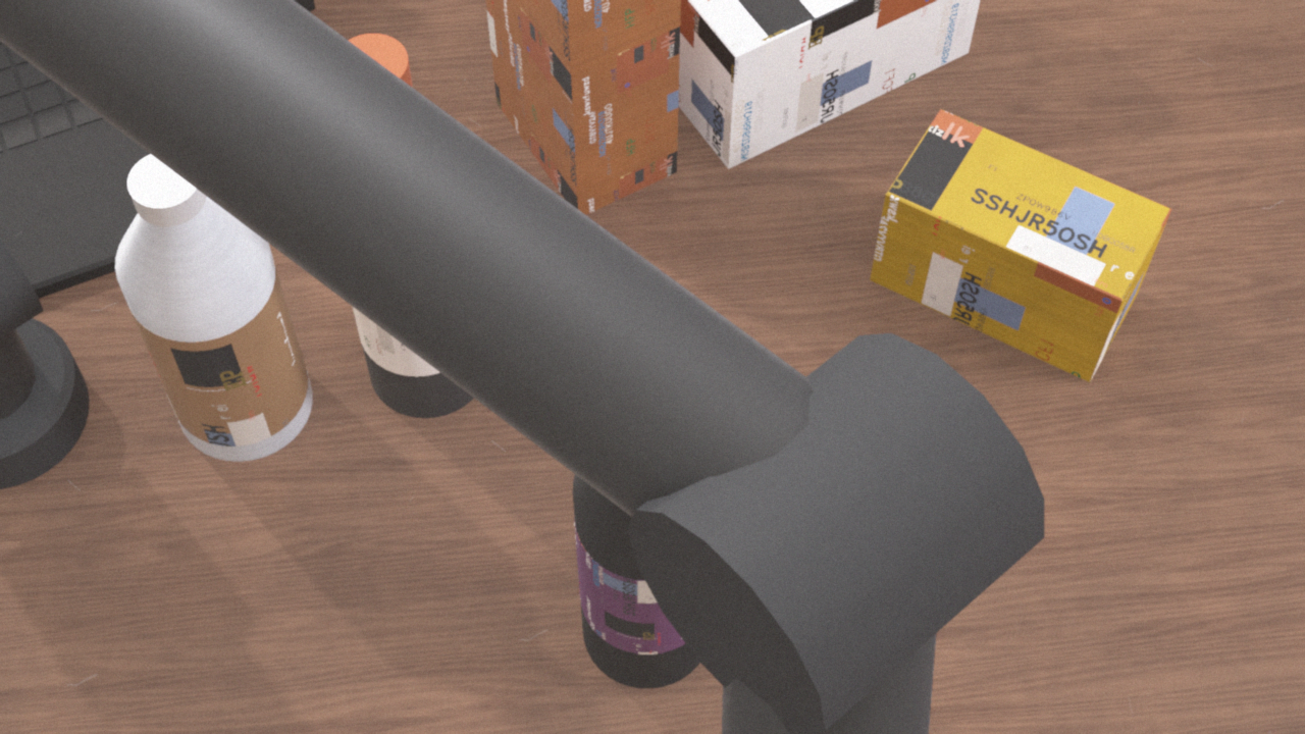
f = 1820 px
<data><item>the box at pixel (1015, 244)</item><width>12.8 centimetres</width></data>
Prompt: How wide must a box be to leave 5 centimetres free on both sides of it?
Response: Going by the figure you gave, it's 22.8 centimetres.

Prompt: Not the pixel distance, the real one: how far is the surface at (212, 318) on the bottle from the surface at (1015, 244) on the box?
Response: I get 37.7 centimetres.

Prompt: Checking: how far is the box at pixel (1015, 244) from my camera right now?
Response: Depth: 87.3 centimetres.

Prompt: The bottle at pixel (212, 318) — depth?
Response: The camera is 79.1 centimetres from the bottle at pixel (212, 318).

